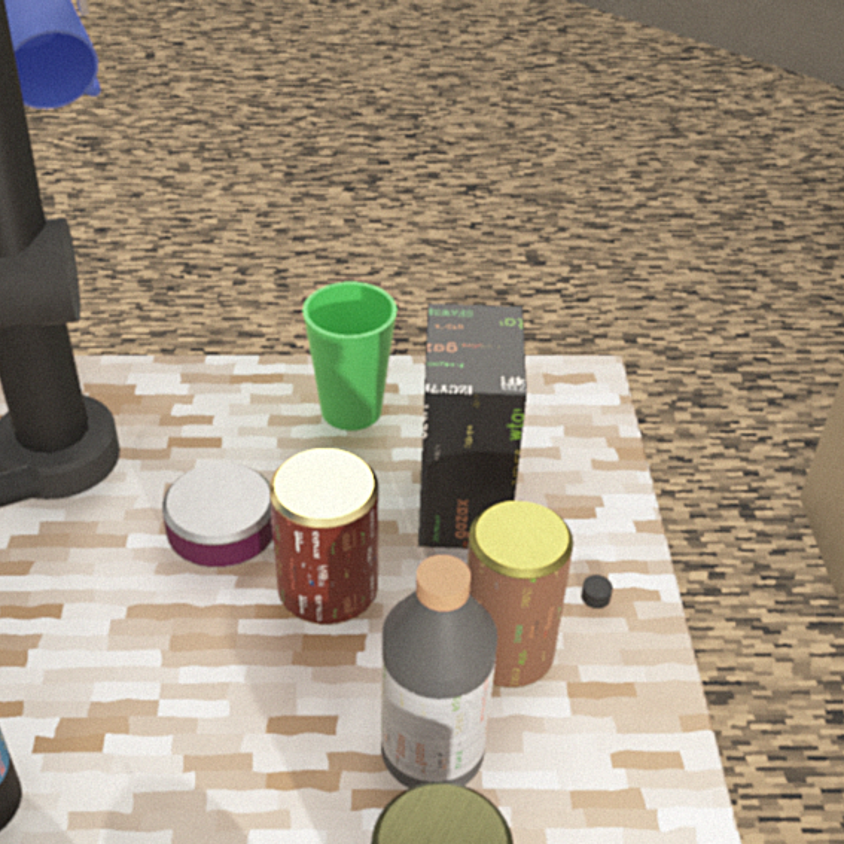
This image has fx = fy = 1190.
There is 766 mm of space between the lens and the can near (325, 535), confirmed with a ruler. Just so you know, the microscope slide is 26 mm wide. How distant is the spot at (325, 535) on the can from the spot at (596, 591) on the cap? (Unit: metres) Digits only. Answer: 0.207
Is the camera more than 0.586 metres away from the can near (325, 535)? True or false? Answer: True.
